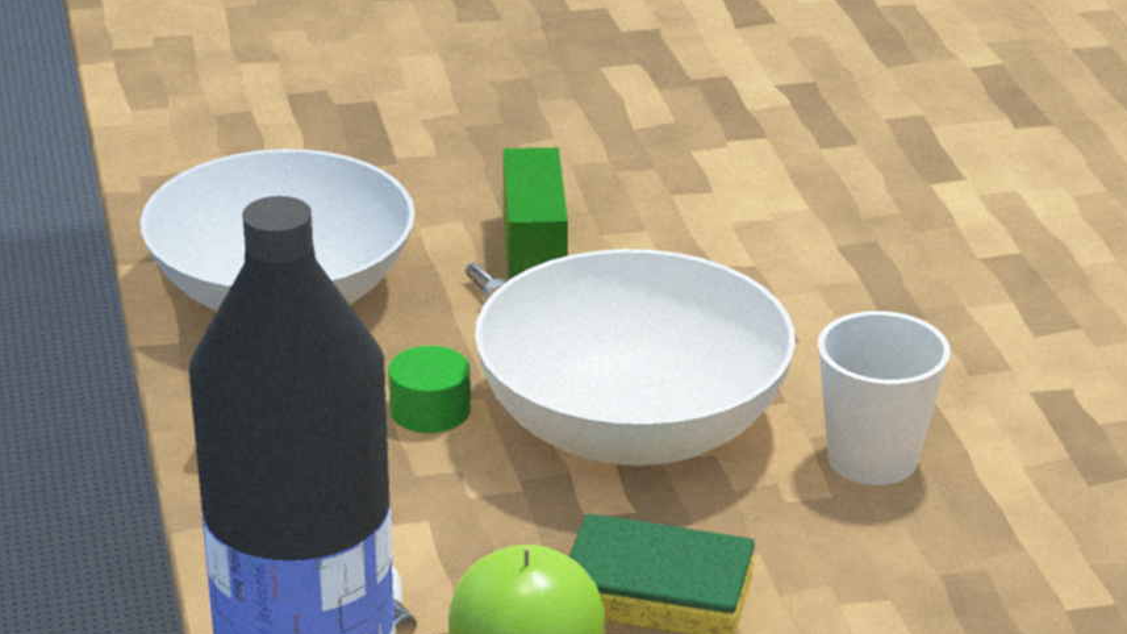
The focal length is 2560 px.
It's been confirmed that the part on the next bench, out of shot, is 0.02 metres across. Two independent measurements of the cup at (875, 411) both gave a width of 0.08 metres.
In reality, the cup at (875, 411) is 0.08 metres wide.
